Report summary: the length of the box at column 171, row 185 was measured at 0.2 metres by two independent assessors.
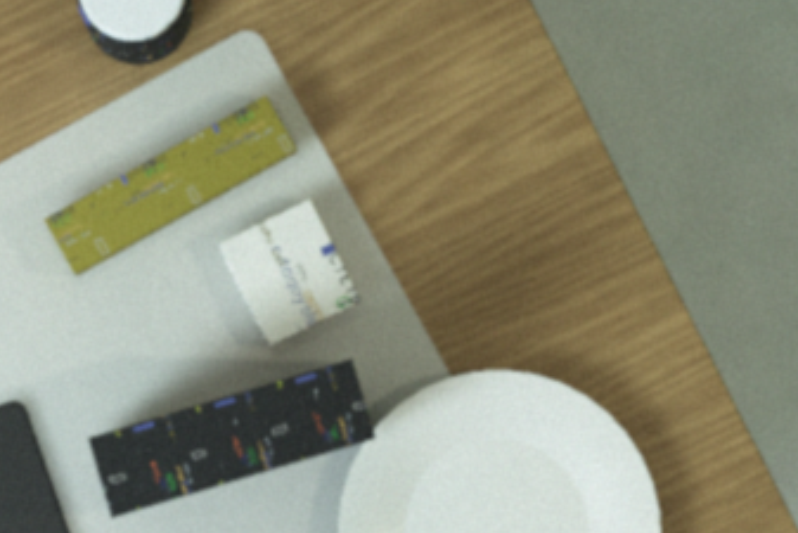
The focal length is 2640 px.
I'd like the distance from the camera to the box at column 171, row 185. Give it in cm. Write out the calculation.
Physical span: about 20.0 cm (as stated)
Endpoints: (59, 248), (282, 123)
Span in the image = sqrt((282 - 59)^2 + (248 - 123)^2) = 256 px
Distance from the camera = focal length * physical span / span in the image = 2640 * 20.0 / 256 = 206.2 cm
